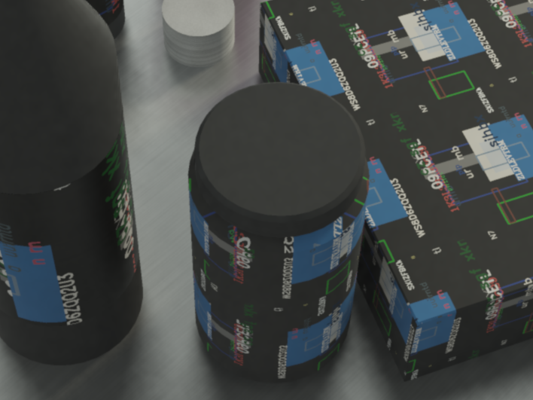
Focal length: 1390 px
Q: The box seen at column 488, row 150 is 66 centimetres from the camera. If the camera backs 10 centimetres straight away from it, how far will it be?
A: That comes to 76 centimetres.
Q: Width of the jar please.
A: Width-wise, the jar comes in at 7 centimetres.
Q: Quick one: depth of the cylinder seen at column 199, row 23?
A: The camera sees the cylinder seen at column 199, row 23 at a depth of 75 centimetres.
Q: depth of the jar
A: The distance from the camera to the jar is 54 centimetres.
